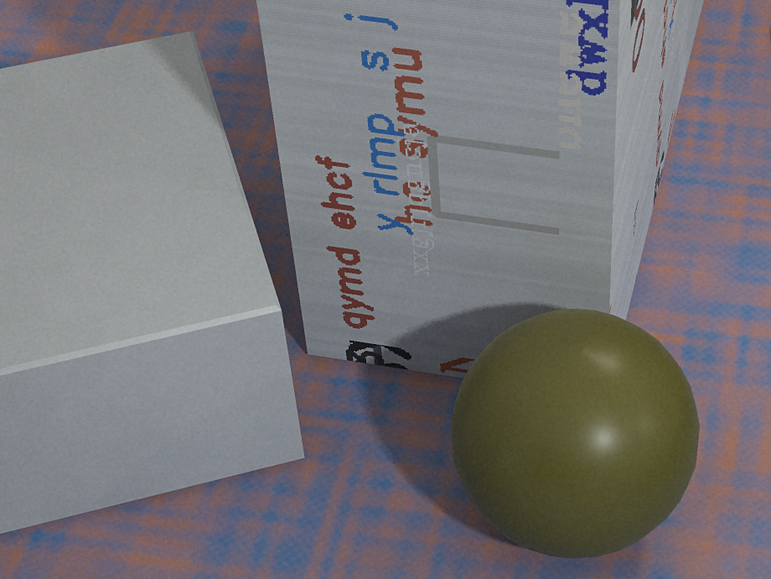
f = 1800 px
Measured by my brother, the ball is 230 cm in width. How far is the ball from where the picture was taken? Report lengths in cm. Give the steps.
230 cm can't be right, so I'll go by the picture.
Actual size ≈ 4.2 cm
Edges: (464, 489), (686, 378)
Size in the image = √((686 - 464)² + (489 - 378)²) = 248 px
Distance = focal length · actual size / size in the image = 1800 · 4.2 / 248 = 30.5 cm
